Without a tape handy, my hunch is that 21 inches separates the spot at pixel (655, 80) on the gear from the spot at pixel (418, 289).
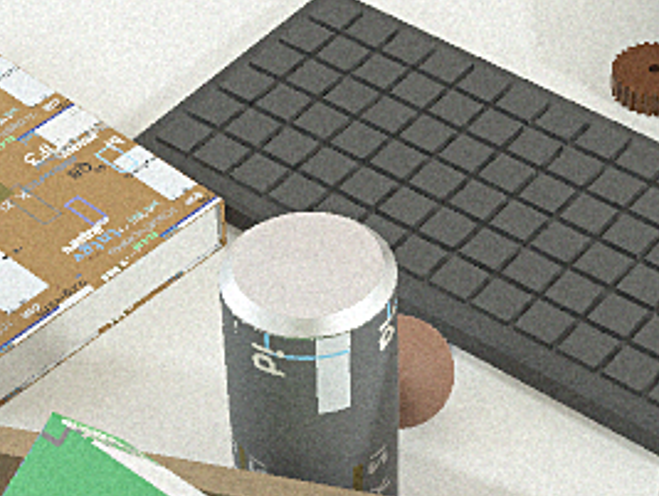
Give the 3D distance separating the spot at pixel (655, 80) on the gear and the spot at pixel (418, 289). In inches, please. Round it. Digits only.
6
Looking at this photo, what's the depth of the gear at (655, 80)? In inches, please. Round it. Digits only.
37
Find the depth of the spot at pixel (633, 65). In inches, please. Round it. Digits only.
37
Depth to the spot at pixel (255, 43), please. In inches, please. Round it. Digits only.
38
